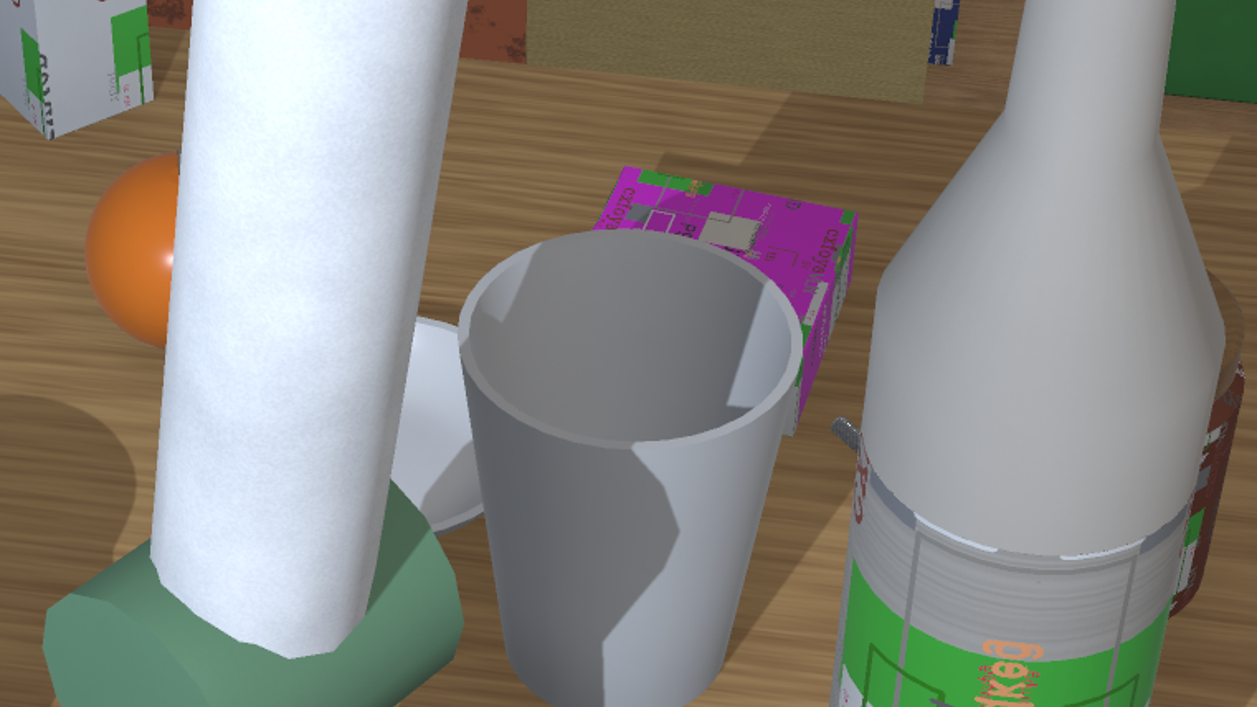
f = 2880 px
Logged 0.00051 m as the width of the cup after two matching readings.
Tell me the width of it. About 0.078 m, going by the photo. Is 0.00051 m a typo?
